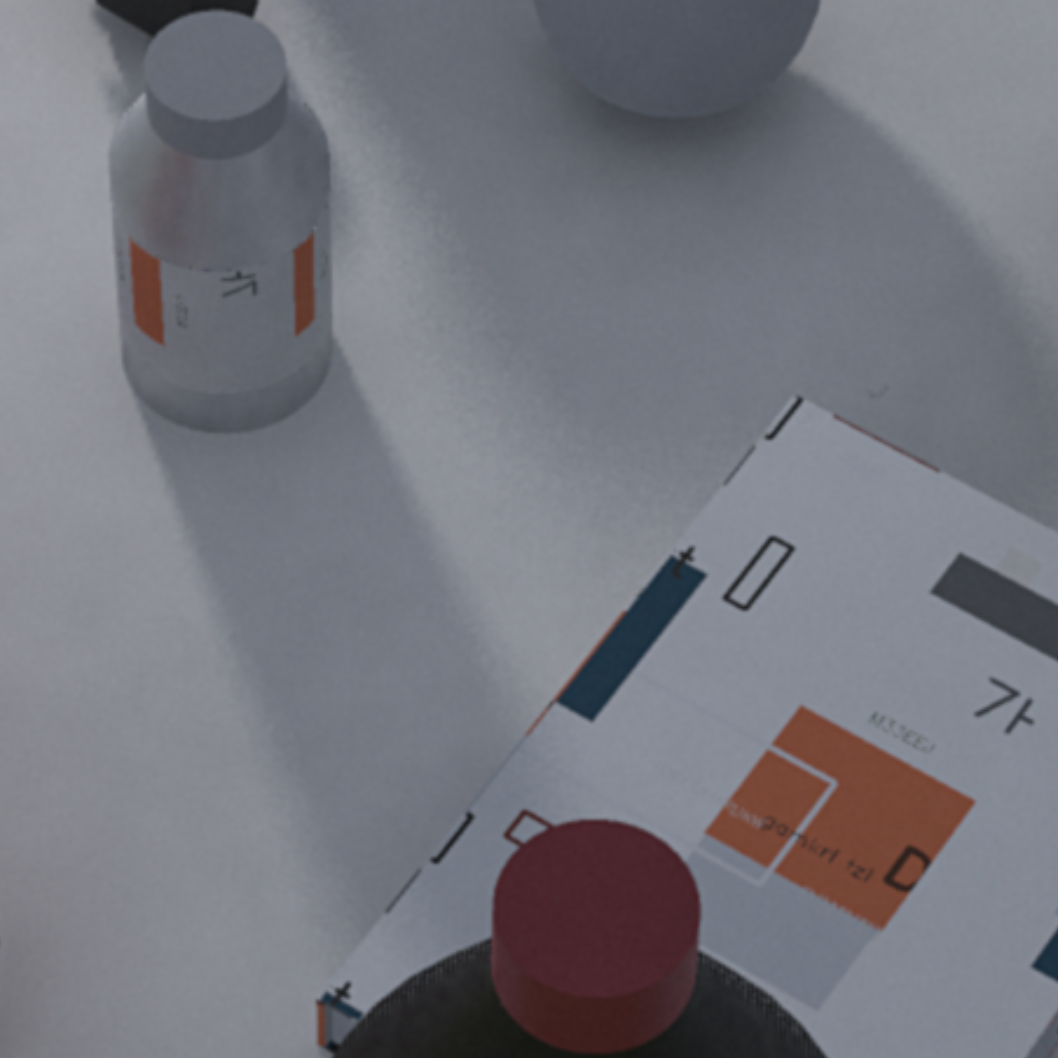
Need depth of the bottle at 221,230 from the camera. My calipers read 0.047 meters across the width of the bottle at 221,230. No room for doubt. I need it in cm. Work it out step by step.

Actual size ≈ 4.7 cm (from the question)
Endpoints: (112, 225), (328, 219)
Size in pixels = √((328 − 112)² + (225 − 219)²) = 216 px
Focal length ≈ 5580 px
Depth = focal length × actual size ÷ size in pixels = 5580 × 4.7 ÷ 216 = 121.4 cm
